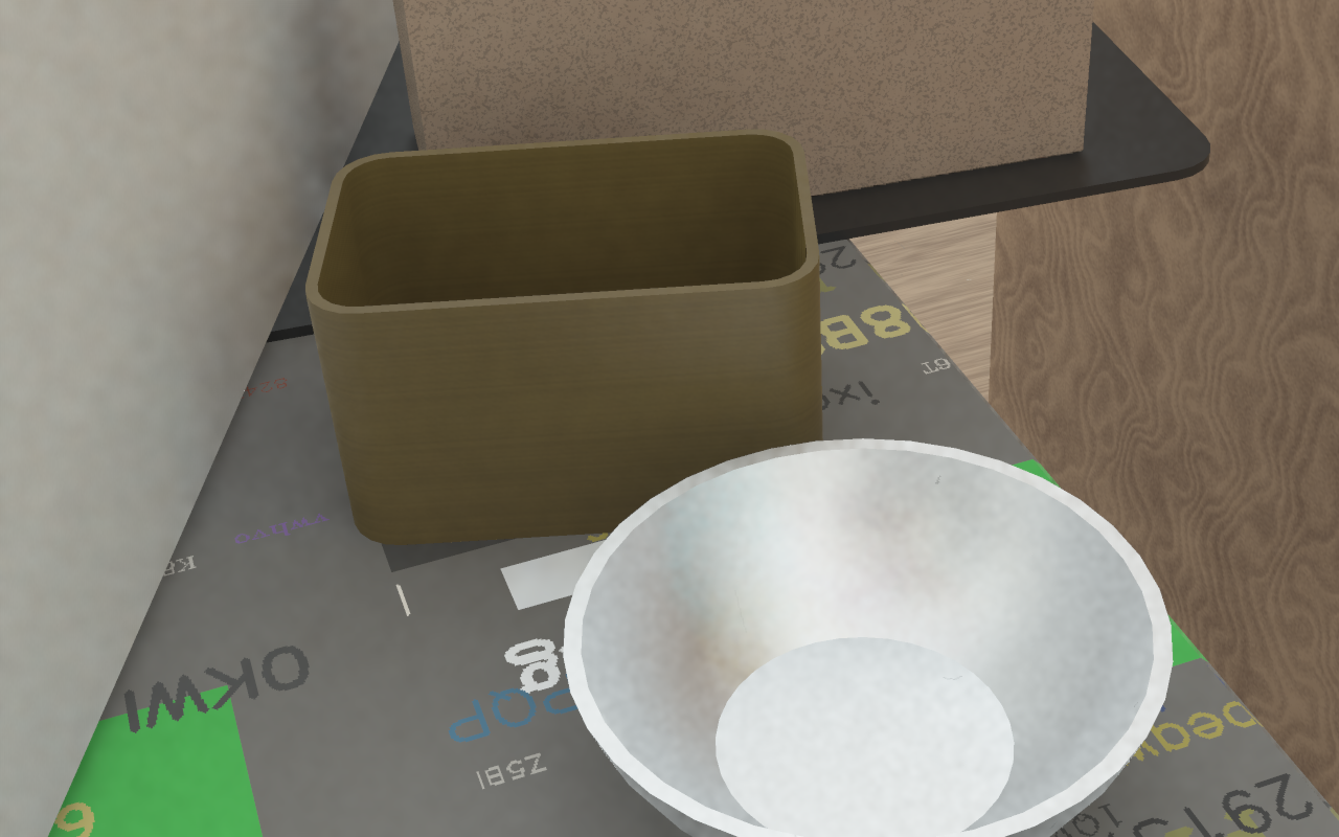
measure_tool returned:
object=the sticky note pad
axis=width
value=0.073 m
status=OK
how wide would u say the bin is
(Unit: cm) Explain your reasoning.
Depth ~ 36.6 cm
Opposite edges: (318, 354), (820, 321)
Size in pixels = sqrt((820 - 318)**2 + (354 - 321)**2) = 503 px
Focal length ~ 1900 px
Real size = depth * size in pixels / focal length = 36.6 * 503 / 1900 = 9.7 cm
